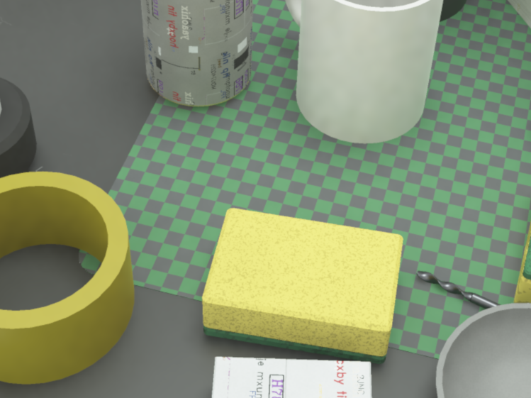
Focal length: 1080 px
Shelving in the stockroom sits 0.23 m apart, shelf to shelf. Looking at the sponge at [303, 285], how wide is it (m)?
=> 0.066 m.
